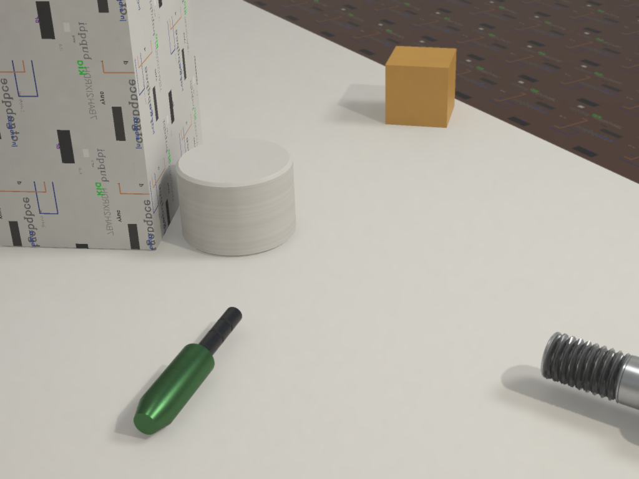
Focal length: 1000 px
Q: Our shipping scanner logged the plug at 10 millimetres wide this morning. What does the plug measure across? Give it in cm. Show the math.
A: Real size ~ 1.0 cm (given)
No estimate is needed, so the answer is 1.0 cm.
